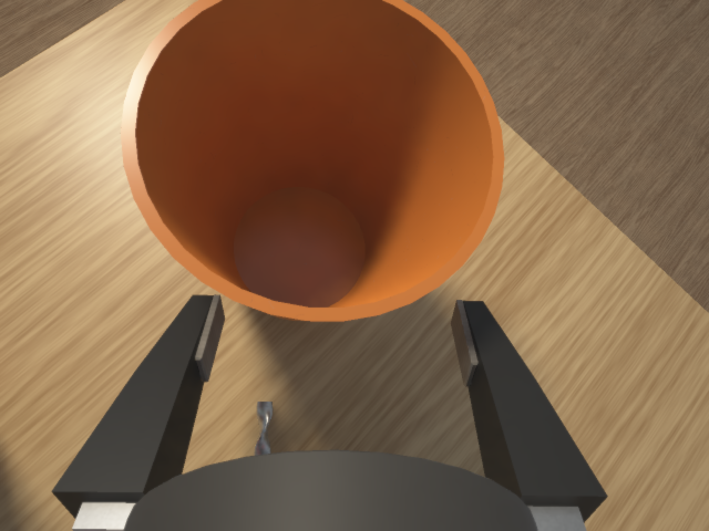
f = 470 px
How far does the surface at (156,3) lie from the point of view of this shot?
around 23.2 cm

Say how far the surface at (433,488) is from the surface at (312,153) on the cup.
around 14.8 cm

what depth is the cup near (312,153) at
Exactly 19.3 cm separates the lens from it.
19.3 cm

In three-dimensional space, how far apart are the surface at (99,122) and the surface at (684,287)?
around 148.3 cm

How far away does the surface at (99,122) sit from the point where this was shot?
around 21.3 cm

